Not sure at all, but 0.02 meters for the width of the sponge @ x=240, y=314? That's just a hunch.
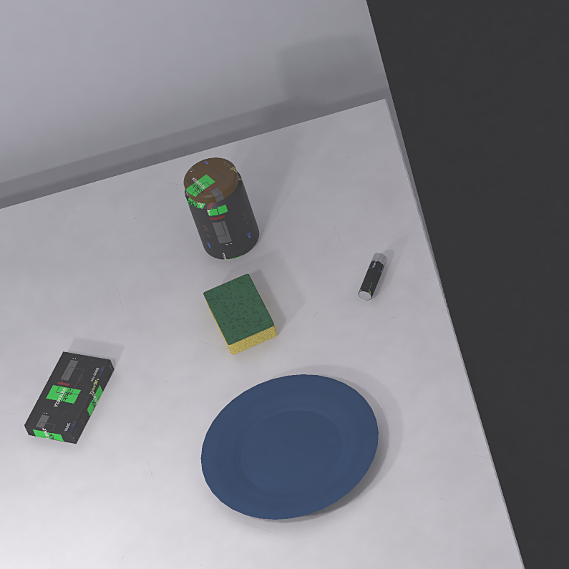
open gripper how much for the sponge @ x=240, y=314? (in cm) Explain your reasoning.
Distance: about 337.9 cm
Edge pixels: (217, 325), (263, 303)
Size in the image = sqrt((263 - 217)^2 + (325 - 303)^2) = 51 px
Focal length: about 2660 px
True size = distance * size in the image / focal length = 337.9 * 51 / 2660 = 6.5 cm
